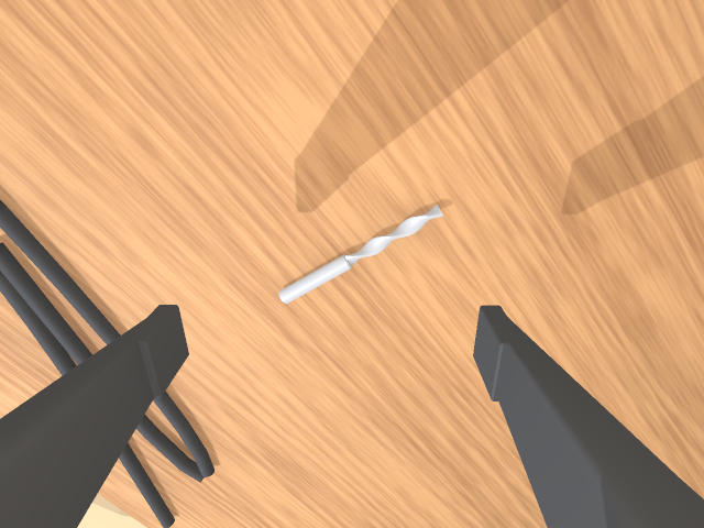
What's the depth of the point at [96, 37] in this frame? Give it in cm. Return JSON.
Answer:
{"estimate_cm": 13.1}
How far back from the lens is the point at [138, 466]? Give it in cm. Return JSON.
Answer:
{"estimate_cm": 20.5}
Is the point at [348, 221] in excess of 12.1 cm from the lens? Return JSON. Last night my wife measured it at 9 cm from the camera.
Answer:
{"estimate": false}
